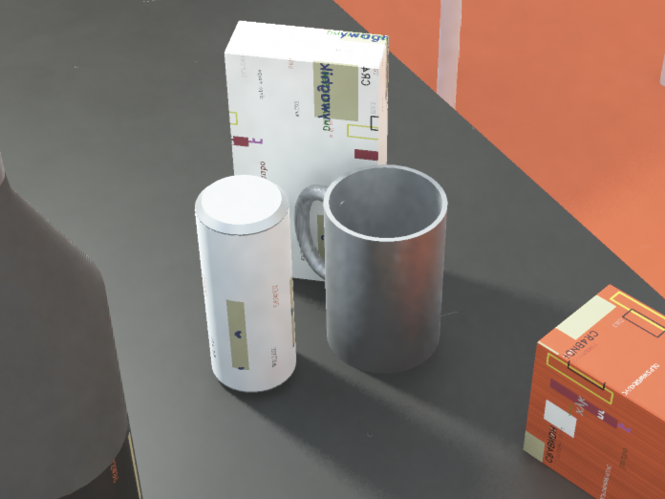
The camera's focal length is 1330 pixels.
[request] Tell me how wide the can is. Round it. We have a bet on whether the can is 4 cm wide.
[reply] about 5 cm
